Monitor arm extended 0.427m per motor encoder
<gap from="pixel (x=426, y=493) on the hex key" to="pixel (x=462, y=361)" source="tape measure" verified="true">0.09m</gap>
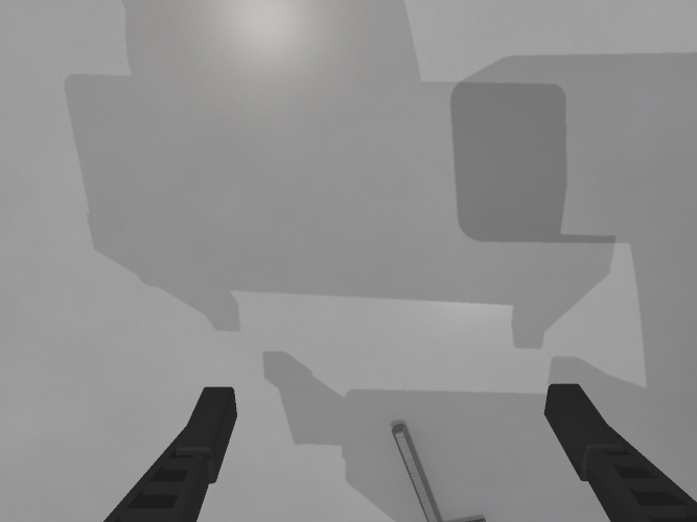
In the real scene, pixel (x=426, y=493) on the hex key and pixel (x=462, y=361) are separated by 0.09m, point to point.
